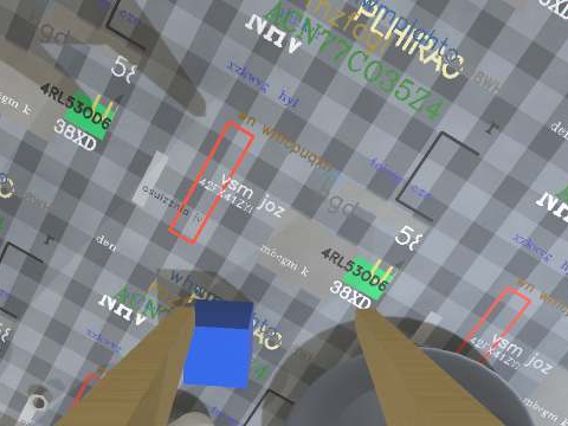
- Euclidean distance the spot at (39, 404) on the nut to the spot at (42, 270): 10.1 cm
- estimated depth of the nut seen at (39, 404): 29.6 cm
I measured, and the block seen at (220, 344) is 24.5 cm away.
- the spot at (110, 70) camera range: 25.1 cm
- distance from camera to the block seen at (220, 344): 24.5 cm
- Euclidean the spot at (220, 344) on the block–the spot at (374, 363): 14.1 cm
